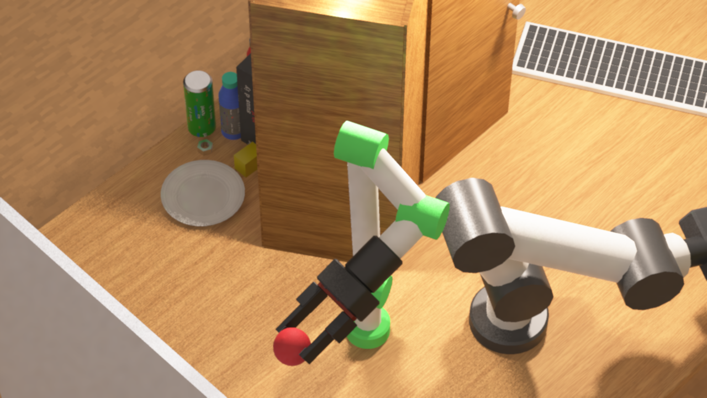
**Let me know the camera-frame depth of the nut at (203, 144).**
Roughly 11.6 ft.

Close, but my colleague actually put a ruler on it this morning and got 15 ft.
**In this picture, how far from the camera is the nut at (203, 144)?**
15 ft.

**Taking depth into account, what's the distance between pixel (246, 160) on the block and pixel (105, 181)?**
Roughly 1.1 ft.

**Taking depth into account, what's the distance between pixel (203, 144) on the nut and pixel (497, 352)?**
Roughly 2.9 ft.

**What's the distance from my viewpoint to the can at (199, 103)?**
Roughly 14.7 ft.

